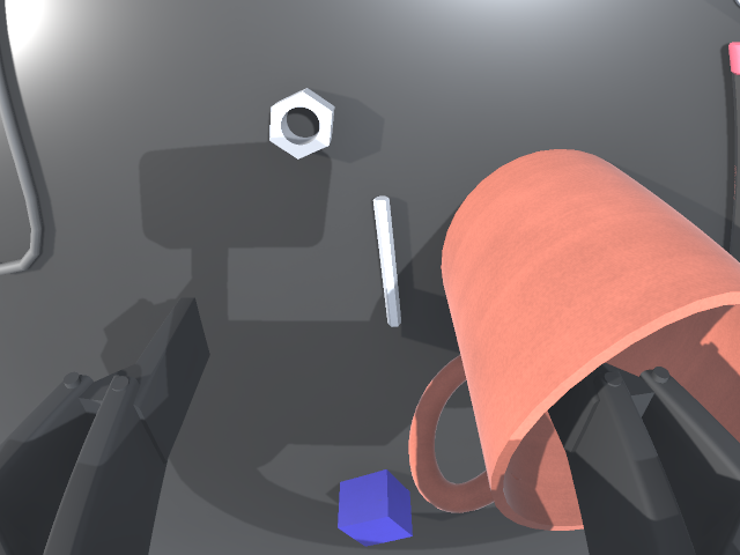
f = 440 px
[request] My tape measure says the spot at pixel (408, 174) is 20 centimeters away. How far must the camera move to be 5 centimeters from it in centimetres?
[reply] 15
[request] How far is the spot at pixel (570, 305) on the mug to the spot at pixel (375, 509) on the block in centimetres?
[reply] 25.6
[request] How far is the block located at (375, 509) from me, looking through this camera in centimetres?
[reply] 29.8
